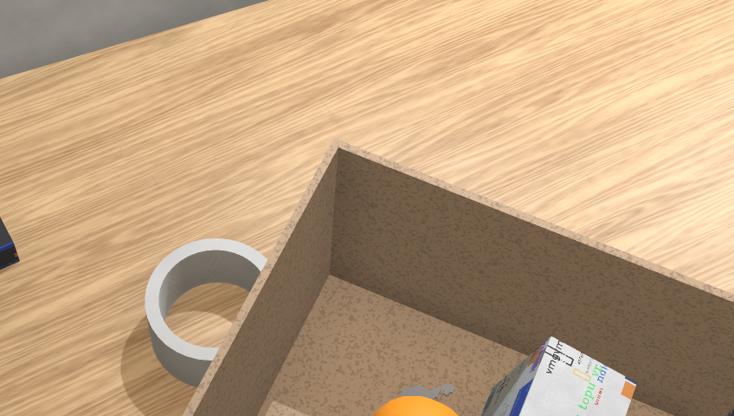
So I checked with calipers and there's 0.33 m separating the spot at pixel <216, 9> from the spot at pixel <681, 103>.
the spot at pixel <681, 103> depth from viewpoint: 0.92 m
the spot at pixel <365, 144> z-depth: 0.89 m
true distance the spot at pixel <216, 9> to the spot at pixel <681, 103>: 0.33 m
